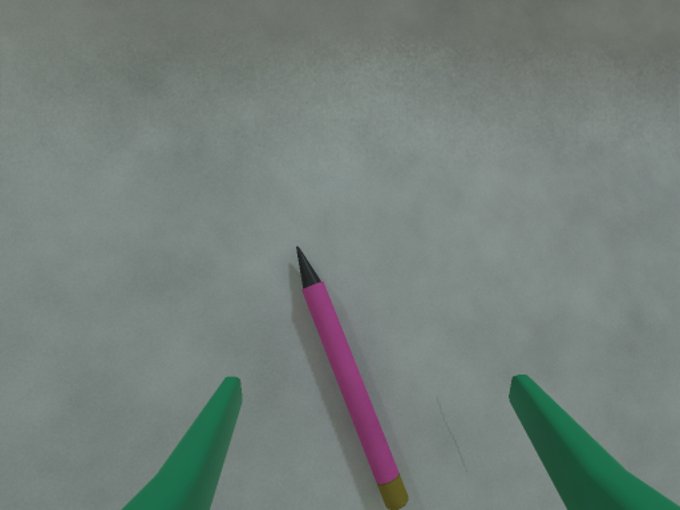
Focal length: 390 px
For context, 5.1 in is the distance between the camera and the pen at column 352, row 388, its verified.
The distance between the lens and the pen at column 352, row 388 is 5.1 in.
